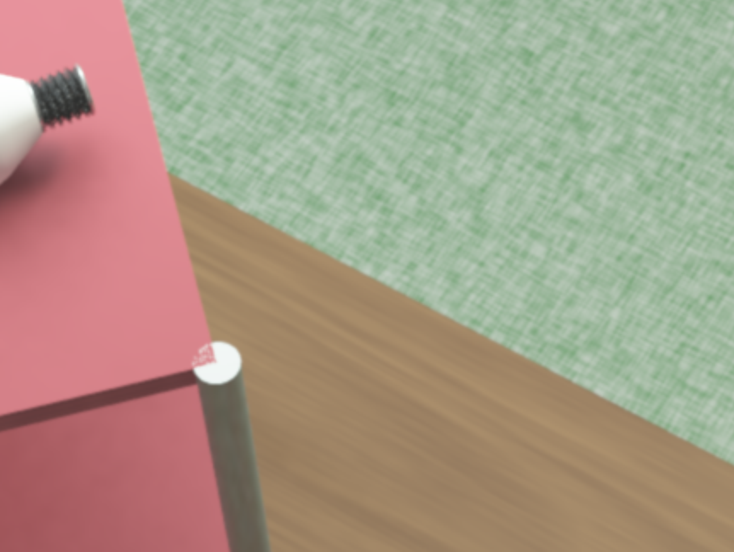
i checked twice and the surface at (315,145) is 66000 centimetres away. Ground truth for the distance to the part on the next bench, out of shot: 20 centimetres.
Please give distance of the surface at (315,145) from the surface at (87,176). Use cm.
147 centimetres
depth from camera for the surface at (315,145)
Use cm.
It looks closer to 223 centimetres, so I'd double-check that 66000 centimetres.
